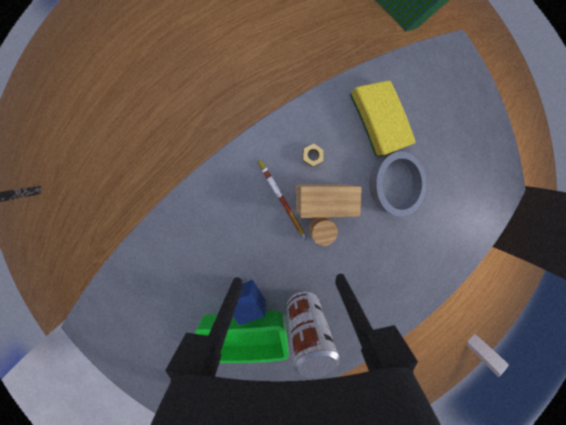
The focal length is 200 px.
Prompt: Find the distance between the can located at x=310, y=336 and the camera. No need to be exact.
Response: Approximately 0.2 m.

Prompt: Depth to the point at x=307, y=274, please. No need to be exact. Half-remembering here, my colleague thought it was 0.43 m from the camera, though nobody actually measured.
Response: Approximately 0.3 m.

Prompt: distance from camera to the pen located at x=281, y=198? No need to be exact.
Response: Approximately 0.27 m.

